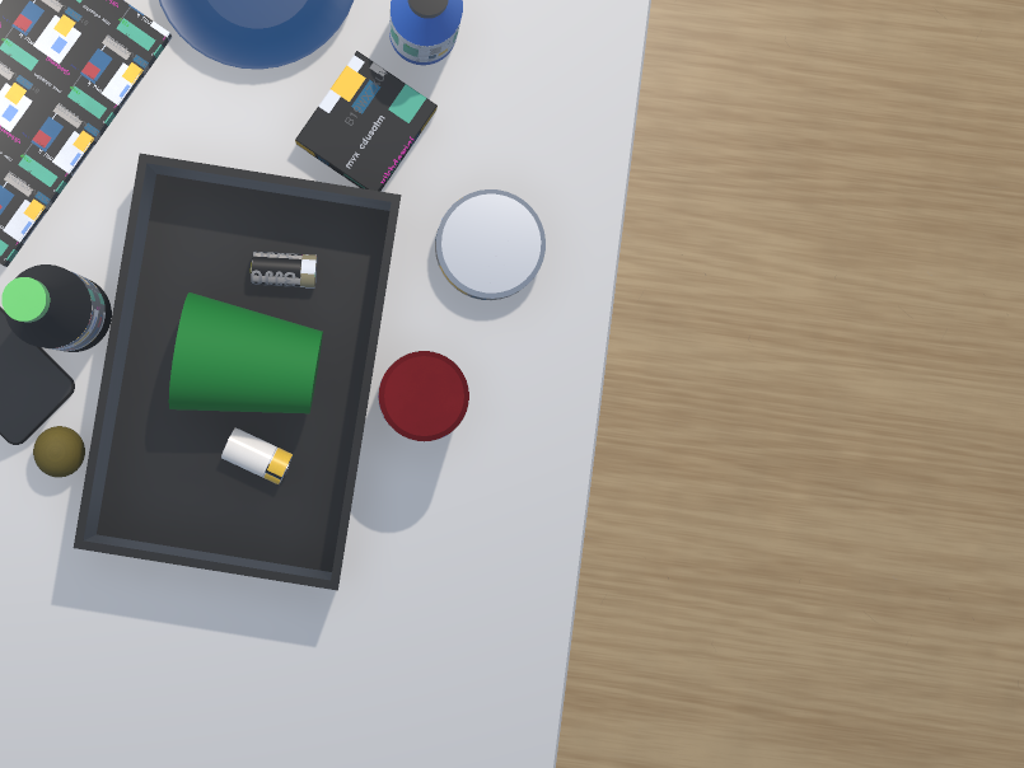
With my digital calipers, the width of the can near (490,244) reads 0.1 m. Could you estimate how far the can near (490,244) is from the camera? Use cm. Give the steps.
Physical span = 10.0 cm (from the question)
Edge pixels: (435, 244), (545, 244)
Apparent span = 545 - 435 = 110 px
Focal length: about 2020 px
Distance from the camera = focal length * physical span / apparent span = 2020 * 10.0 / 110 = 183.6 cm
